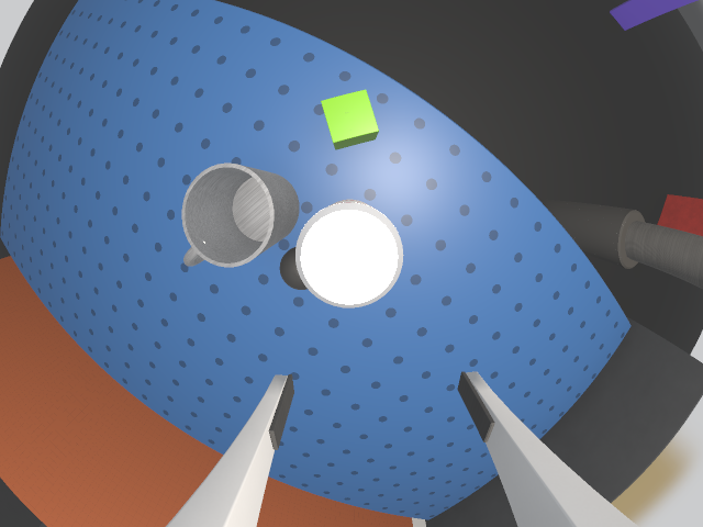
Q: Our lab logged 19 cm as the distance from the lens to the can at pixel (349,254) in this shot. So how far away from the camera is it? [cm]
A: 19 cm
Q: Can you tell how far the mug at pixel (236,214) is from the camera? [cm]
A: 31.7 cm
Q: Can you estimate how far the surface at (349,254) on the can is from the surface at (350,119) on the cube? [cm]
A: 15 cm
